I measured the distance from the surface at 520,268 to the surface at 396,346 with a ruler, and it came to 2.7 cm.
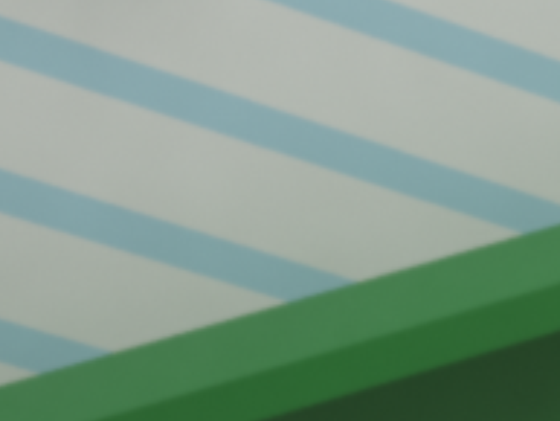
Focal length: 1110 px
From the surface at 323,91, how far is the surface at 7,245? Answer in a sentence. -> The vector from the surface at 323,91 to the surface at 7,245 has a length of 6.1 cm.
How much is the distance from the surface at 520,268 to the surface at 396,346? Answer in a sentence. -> The segment joining the surface at 520,268 and the surface at 396,346 has a length of 2.7 cm.
